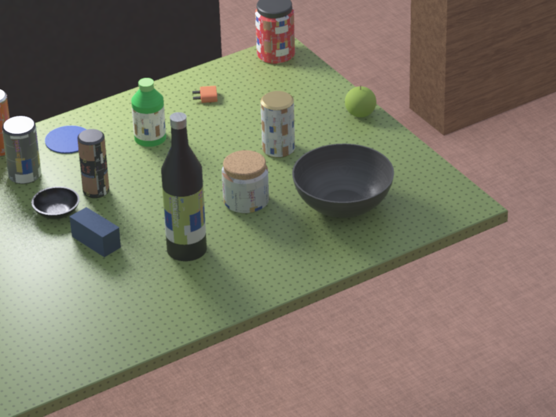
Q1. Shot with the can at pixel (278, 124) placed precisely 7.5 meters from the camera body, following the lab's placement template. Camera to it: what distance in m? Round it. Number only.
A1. 7.5

